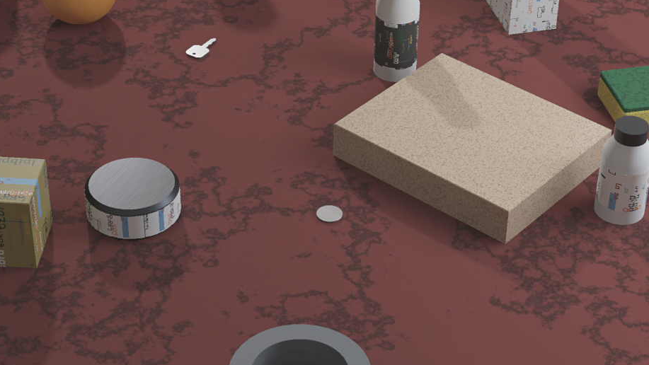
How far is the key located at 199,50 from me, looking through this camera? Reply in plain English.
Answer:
Looks like 6 ft.
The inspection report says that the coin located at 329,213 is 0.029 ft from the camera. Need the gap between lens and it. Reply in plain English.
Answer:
That 0.029 ft doesn't fit this picture. I'd estimate 5 ft.
